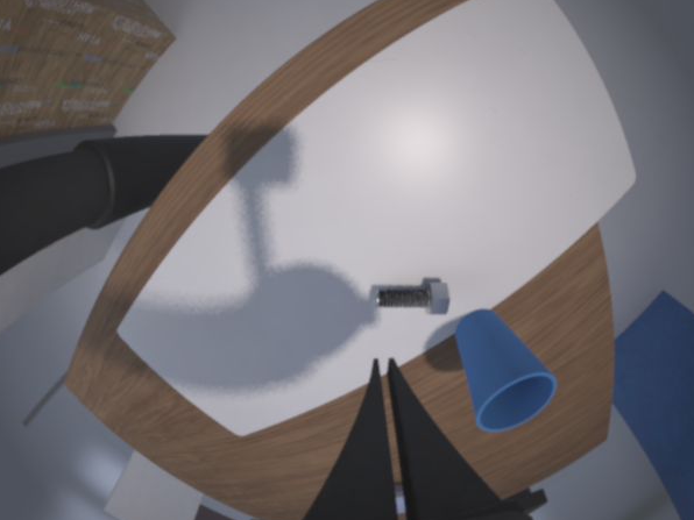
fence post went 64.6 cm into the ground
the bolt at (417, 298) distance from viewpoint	21.1 cm
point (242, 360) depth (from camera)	27 cm
